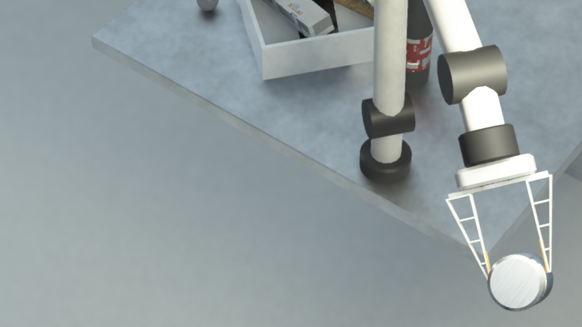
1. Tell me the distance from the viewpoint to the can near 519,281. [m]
1.73
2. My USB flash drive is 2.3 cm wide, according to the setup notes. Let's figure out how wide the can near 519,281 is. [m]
0.07
